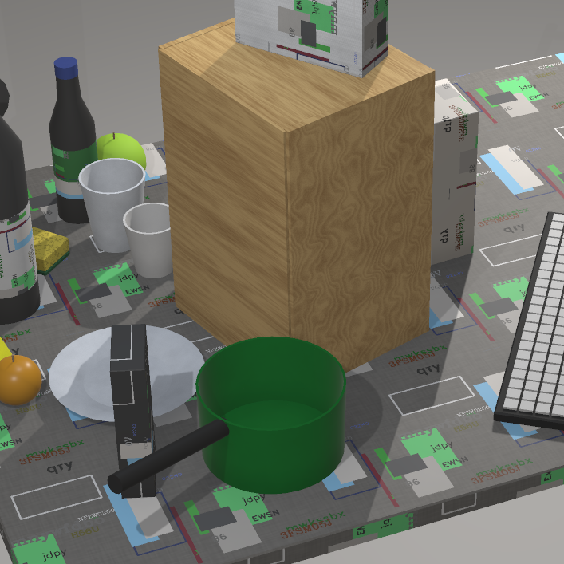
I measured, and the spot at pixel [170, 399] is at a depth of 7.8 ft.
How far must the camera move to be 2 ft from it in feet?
5.8

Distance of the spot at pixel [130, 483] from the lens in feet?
6.9

